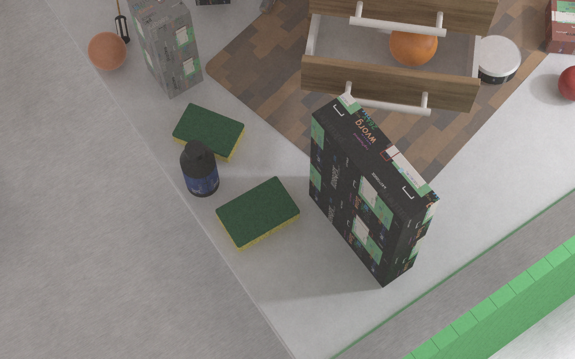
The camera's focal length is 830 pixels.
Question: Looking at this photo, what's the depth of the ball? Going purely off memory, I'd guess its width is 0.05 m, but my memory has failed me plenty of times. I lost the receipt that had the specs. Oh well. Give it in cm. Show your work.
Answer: Real size ~ 6.5 cm
Endpoints: (87, 50), (126, 50)
Apparent size = 126 - 87 = 39 px
Distance = focal length * real size / apparent size = 830 * 6.5 / 39 = 138.3 cm
